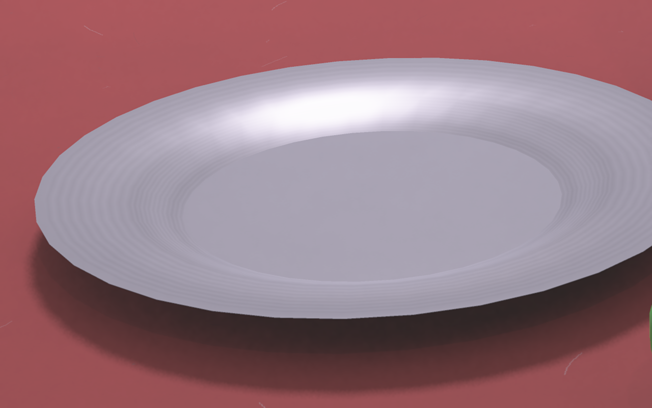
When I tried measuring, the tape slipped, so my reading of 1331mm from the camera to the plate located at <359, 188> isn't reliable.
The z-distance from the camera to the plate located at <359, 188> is 574mm.
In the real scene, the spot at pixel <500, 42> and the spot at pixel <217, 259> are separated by 213mm, point to point.
